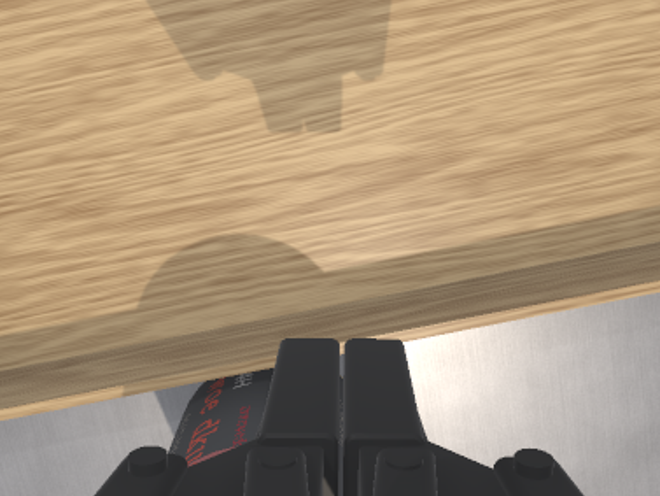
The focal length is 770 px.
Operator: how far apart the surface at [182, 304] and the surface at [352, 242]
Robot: 59 mm
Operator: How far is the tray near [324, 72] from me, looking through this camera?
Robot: 234 mm
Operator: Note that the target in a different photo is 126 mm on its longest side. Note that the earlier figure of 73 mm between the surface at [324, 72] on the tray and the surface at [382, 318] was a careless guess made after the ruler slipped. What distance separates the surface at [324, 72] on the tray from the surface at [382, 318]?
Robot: 76 mm
